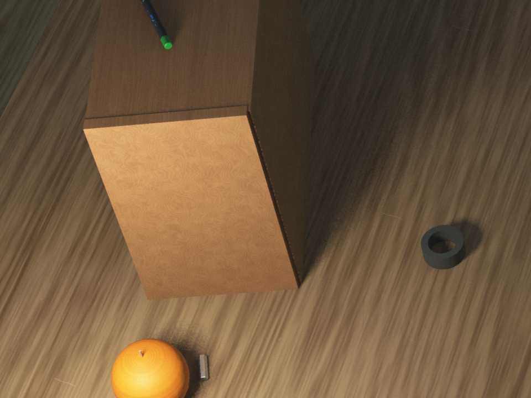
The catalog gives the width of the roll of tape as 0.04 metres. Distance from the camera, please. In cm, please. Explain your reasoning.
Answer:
Actual size = 4.0 cm (as stated)
Opposite edges: (422, 252), (464, 242)
Size in the image = √((464 − 422)² + (252 − 242)²) = 43 px
Focal length ≈ 2430 px
Depth = focal length × actual size / size in the image = 2430 × 4.0 / 43 = 226.0 cm
